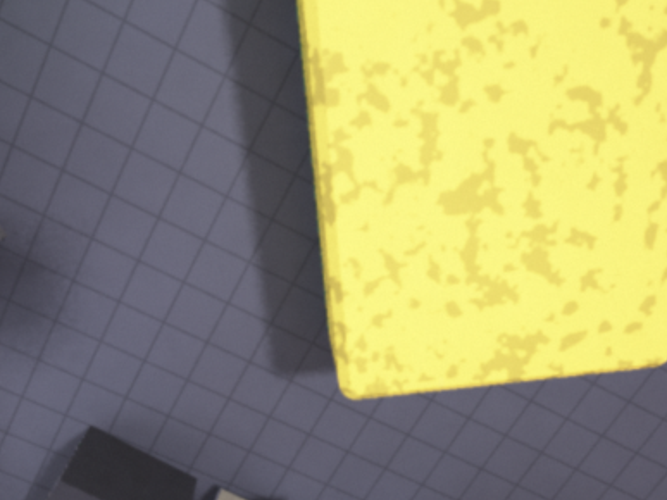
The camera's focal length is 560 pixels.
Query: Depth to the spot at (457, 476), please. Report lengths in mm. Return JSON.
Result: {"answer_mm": 158}
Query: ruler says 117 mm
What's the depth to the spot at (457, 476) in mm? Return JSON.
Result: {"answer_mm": 117}
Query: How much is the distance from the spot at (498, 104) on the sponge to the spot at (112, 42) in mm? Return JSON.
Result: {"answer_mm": 60}
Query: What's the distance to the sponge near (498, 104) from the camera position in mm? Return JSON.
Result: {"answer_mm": 72}
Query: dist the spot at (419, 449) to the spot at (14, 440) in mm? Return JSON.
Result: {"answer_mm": 81}
